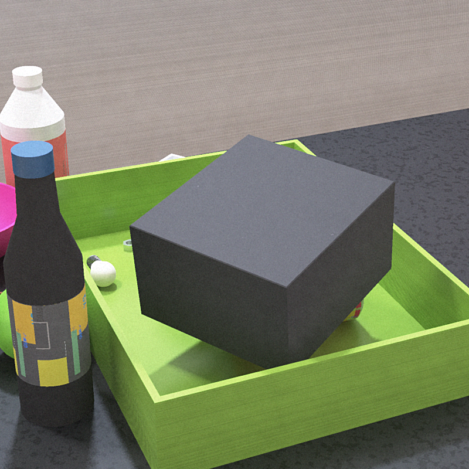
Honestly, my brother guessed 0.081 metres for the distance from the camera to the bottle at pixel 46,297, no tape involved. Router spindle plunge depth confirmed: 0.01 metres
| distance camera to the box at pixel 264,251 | 0.827 metres |
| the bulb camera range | 1.028 metres |
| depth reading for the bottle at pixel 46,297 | 0.799 metres |
